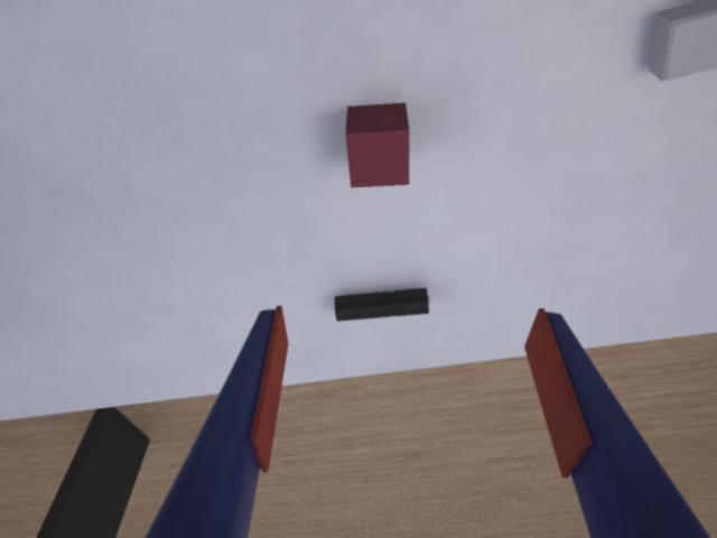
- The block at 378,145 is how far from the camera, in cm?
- around 22.4cm
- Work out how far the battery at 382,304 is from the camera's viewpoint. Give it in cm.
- around 32.2cm
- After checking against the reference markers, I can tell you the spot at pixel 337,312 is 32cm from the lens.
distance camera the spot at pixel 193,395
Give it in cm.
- around 42.5cm
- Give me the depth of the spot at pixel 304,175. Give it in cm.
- around 26.6cm
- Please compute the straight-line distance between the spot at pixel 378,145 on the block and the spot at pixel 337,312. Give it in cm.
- around 13.5cm
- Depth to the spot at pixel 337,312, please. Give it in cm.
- 32cm
